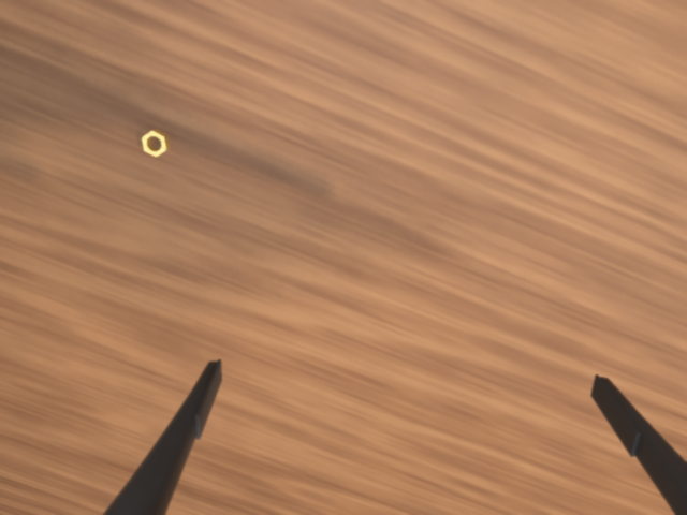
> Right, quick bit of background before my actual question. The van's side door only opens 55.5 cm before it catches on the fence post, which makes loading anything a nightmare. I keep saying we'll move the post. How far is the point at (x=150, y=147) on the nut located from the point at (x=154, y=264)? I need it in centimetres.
I'd say 5.6 cm.
